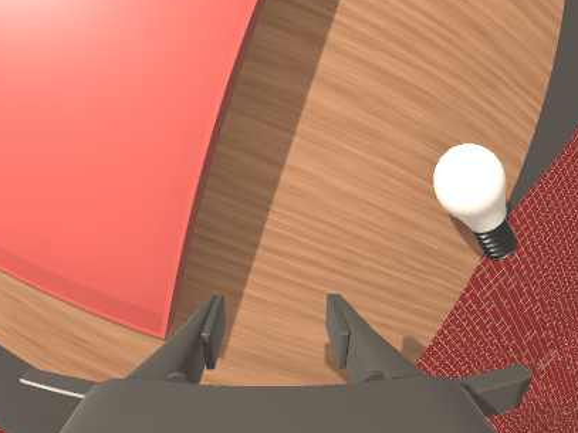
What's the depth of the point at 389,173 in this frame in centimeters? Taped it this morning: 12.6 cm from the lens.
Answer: 12.6 cm
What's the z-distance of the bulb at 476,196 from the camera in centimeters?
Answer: Roughly 10 cm
